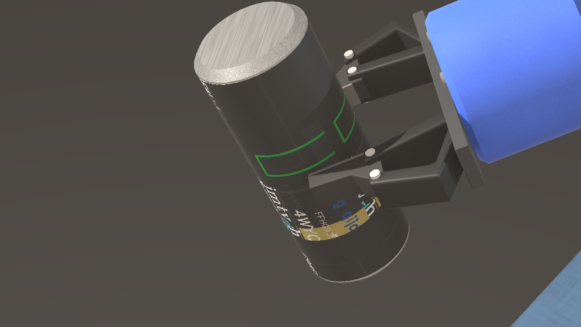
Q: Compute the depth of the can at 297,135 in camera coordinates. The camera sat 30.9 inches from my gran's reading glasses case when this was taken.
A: The can at 297,135 sits about 19.8 inches away.
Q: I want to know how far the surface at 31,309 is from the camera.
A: It's about 66.5 inches away.
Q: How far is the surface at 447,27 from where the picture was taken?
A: The camera is 19.7 inches from the surface at 447,27.
